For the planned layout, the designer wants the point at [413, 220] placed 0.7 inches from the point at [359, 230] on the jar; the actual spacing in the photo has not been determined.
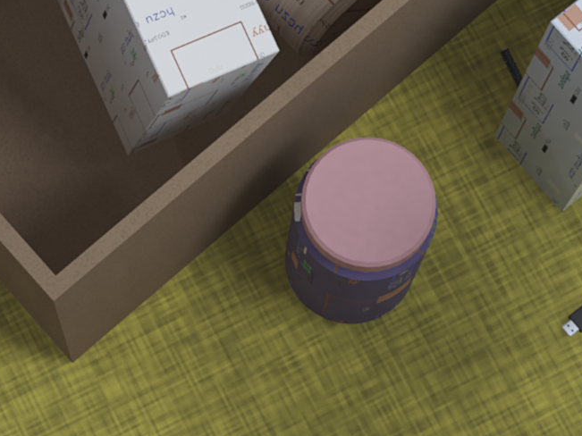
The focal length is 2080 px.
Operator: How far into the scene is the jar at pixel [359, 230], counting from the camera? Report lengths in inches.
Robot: 42.7 inches.
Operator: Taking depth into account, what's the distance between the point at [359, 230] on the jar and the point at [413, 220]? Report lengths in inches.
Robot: 1.1 inches.
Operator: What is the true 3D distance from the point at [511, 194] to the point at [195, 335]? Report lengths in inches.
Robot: 8.1 inches.
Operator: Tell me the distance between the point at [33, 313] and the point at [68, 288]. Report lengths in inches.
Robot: 5.8 inches.
